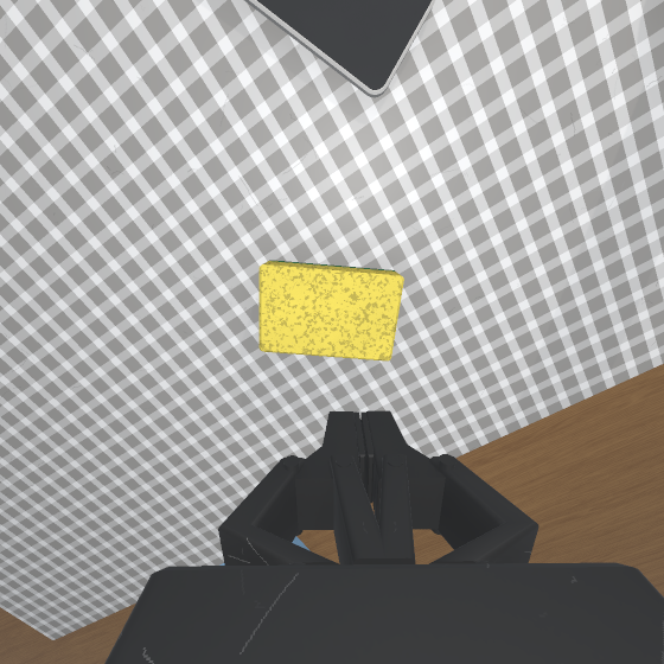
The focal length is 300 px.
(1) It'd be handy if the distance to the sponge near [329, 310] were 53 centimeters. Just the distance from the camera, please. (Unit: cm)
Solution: Around 23.1 centimeters.
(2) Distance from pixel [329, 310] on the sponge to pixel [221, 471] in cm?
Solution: Around 22.8 centimeters.
